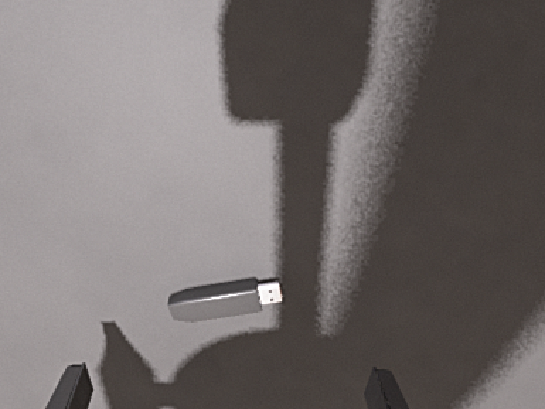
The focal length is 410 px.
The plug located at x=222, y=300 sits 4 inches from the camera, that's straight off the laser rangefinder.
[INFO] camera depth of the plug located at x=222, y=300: 4 inches
